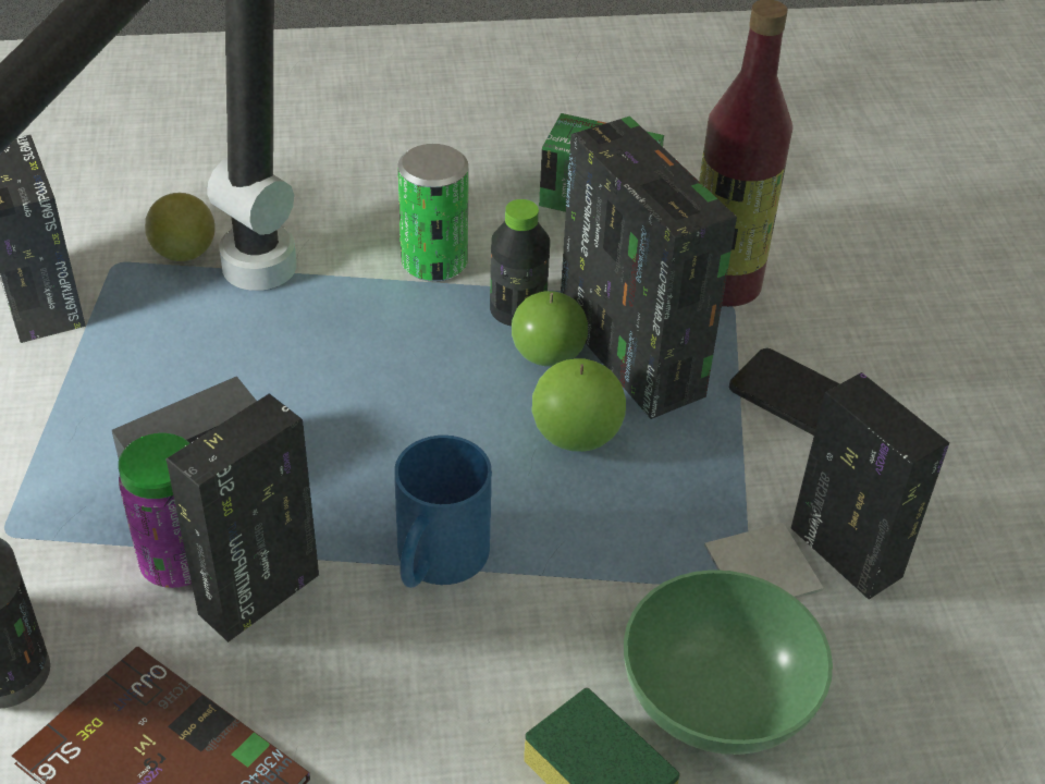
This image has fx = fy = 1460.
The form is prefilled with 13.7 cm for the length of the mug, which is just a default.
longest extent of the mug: 11.8 cm
